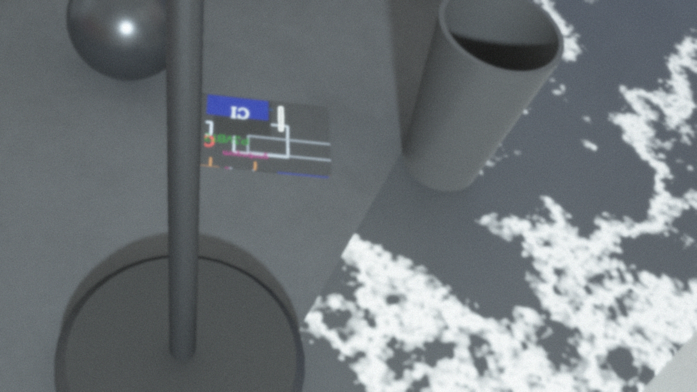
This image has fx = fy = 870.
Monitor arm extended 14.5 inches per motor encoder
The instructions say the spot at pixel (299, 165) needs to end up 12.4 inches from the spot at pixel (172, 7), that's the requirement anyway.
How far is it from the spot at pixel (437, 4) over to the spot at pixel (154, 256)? 11.4 inches.
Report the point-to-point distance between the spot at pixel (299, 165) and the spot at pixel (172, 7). 9.2 inches.
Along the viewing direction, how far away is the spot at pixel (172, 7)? 10.7 inches.
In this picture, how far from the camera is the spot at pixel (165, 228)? 18 inches.
